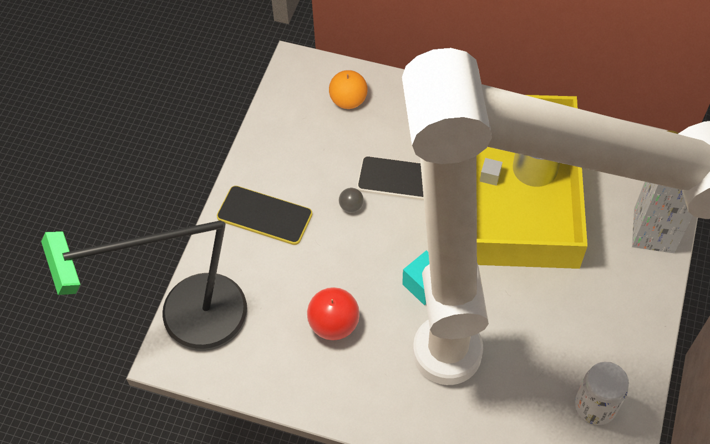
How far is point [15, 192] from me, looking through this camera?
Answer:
Roughly 2.8 meters from the viewpoint.
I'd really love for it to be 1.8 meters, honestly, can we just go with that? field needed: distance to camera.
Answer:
It's roughly 2.8 meters from the lens.
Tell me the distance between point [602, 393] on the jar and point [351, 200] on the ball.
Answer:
0.5 meters
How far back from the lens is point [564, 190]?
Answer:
1.8 meters from the camera.
